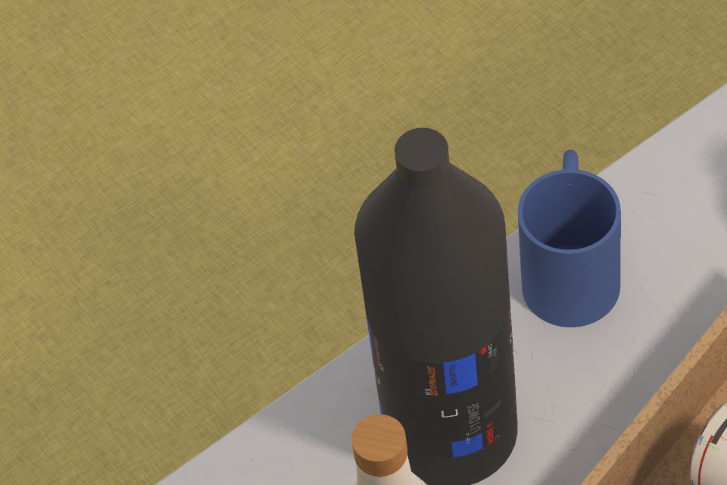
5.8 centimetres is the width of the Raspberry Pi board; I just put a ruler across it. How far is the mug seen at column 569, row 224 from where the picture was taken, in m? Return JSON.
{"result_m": 1.74}
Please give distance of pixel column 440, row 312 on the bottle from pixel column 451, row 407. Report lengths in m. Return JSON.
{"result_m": 0.11}
